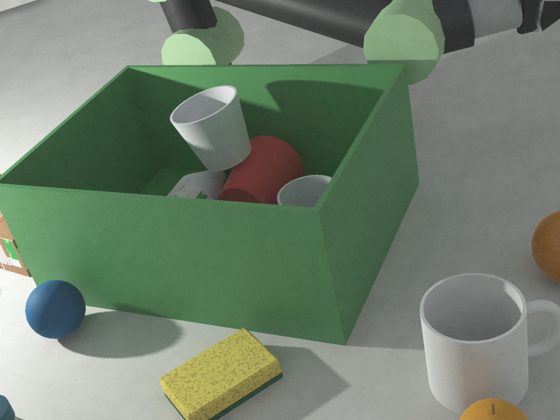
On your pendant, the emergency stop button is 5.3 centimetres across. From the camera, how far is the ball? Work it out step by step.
Real span: about 6.4 cm
Edges: (34, 330), (76, 288)
Span in pixels = sqrt((76 - 34)^2 + (330 - 288)^2) = 59 px
Focal length: about 790 px
Depth = focal length * real span / span in pixels = 790 * 6.4 / 59 = 85.7 cm
